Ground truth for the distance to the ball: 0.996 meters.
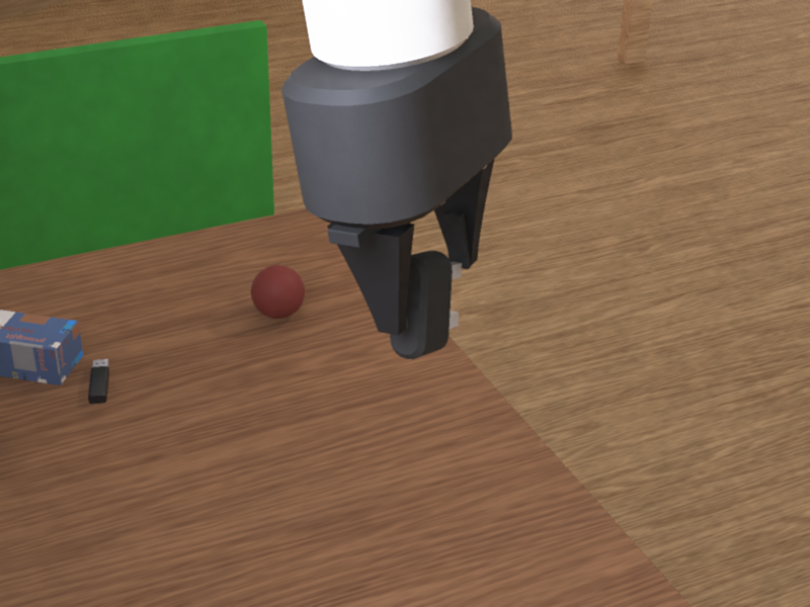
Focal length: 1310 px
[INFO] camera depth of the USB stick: 0.935 meters
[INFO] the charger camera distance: 0.485 meters
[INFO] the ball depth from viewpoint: 0.996 meters
